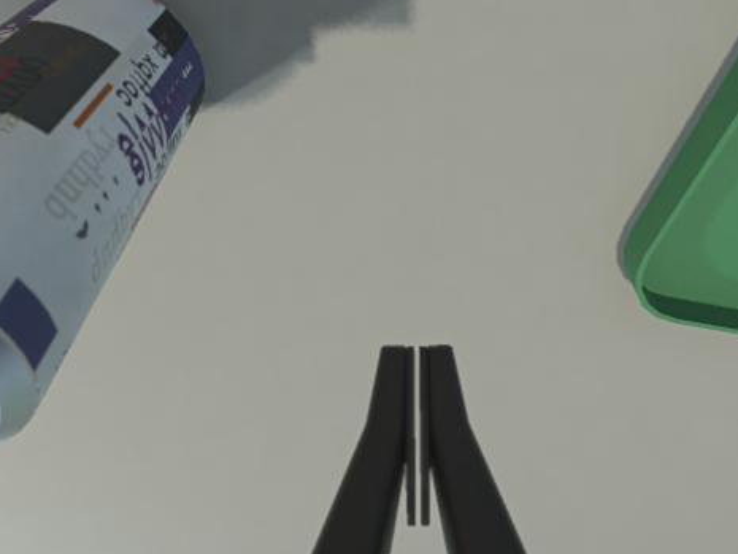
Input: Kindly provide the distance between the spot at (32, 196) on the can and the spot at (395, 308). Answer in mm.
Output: 179
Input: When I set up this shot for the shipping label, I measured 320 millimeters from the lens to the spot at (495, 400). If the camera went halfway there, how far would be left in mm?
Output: 160
